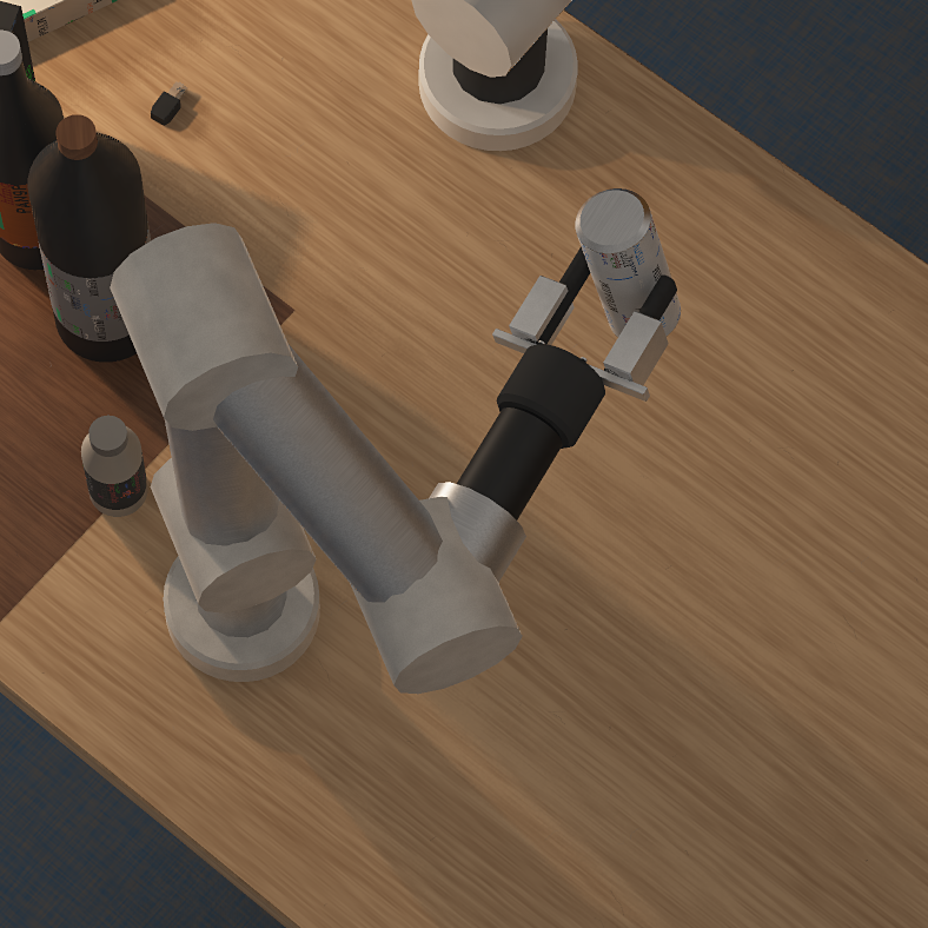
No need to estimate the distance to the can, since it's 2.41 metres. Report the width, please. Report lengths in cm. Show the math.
Depth = 241.0 cm (from the question)
Endpoints: (591, 270), (660, 245)
Size in pixels = sqrt((660 - 591)^2 + (270 - 245)^2) = 73 px
Focal length: about 3470 px
Real size = depth * size in pixels / focal length = 241.0 * 73 / 3470 = 5.1 cm
